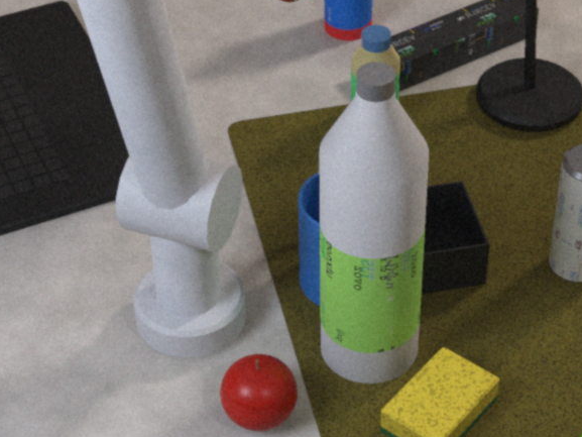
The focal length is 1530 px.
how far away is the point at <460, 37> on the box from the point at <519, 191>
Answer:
21.7 centimeters.
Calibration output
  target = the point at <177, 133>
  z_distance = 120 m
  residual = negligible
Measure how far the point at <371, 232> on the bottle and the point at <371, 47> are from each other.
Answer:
36.6 centimeters.
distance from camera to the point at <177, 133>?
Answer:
That 120 m doesn't fit this picture. I'd estimate 119.6 centimeters.
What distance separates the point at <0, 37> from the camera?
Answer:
171.7 centimeters.
